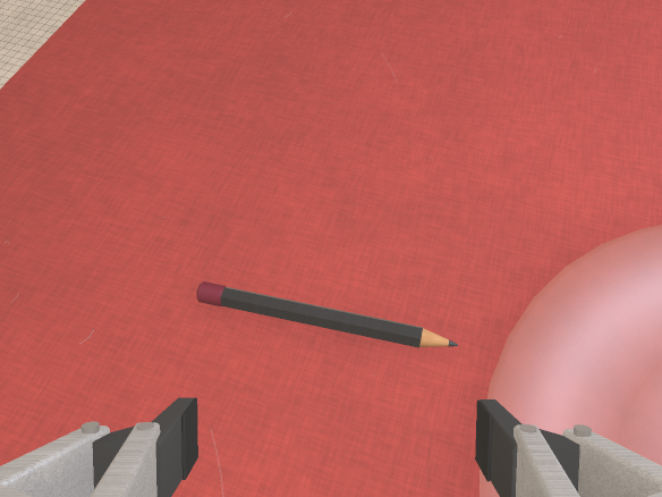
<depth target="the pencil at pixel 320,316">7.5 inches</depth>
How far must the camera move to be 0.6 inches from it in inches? 6.9 inches
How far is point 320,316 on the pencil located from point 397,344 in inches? 1.2 inches
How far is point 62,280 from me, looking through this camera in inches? 8.3 inches
